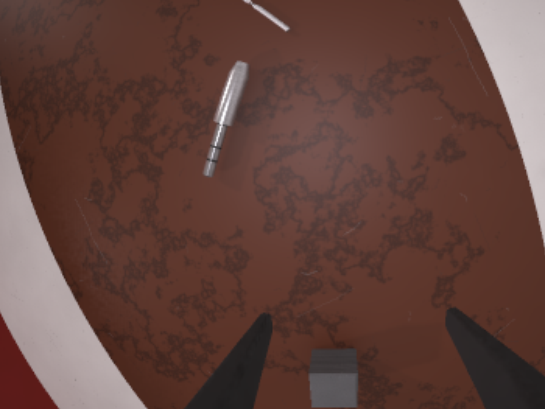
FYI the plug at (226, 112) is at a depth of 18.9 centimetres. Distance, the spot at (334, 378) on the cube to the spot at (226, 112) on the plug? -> Around 16.9 centimetres
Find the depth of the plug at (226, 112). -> 18.9 centimetres
